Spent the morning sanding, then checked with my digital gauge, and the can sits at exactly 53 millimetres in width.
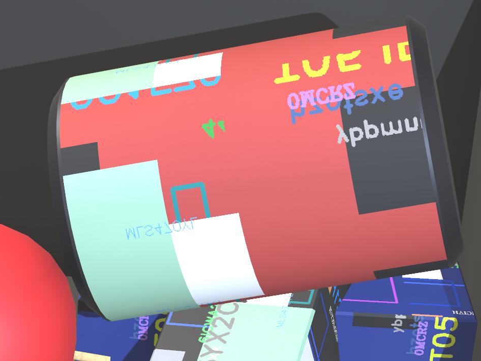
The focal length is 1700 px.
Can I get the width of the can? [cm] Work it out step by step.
Actual size ~ 5.3 cm, as given
No estimate is needed, so the answer is 5.3 cm.
